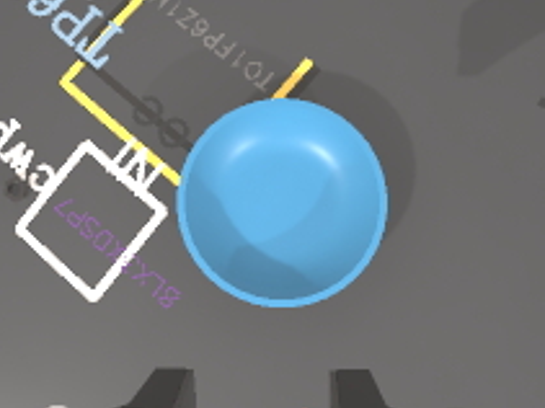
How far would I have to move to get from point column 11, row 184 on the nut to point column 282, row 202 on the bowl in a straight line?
11.9 cm

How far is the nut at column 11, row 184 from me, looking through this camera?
26.1 cm

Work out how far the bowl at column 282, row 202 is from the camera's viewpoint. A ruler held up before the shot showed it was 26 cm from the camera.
26 cm

